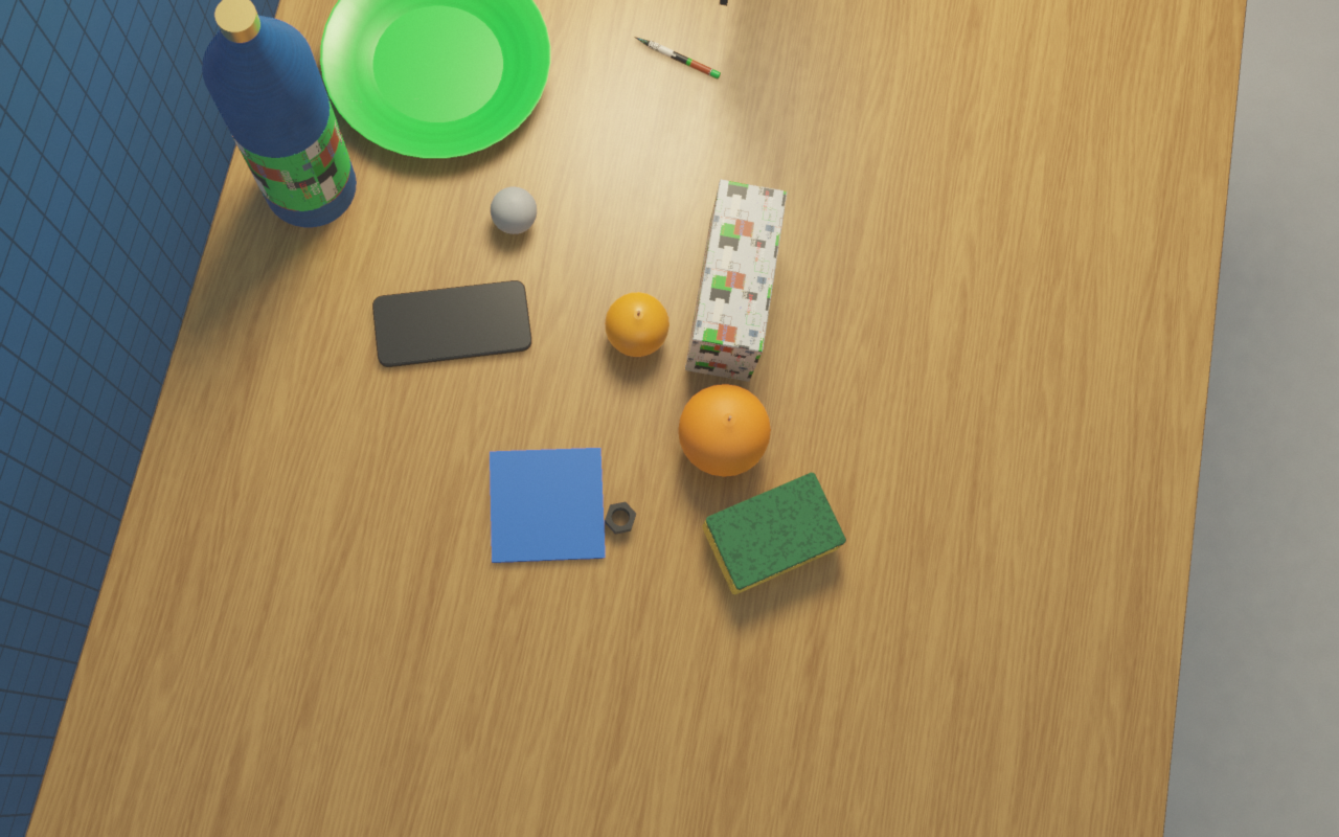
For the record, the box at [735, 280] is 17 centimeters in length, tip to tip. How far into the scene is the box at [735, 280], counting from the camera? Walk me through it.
Actual span = 17.0 cm (as stated)
Endpoints: (721, 375), (752, 186)
Span in the image = √((752 − 721)² + (375 − 186)²) = 192 px
Focal length ≈ 1400 px
Distance from the camera = focal length × actual span / span in the image = 1400 × 17.0 / 192 = 124.0 cm
